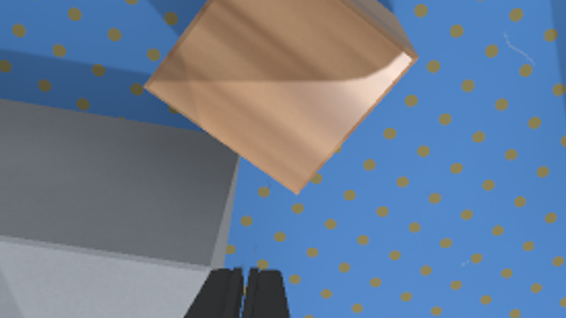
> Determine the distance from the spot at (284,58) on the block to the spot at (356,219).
3.1 inches
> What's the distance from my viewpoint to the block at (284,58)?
5.1 inches
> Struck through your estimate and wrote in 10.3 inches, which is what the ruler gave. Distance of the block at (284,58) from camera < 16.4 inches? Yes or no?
Yes
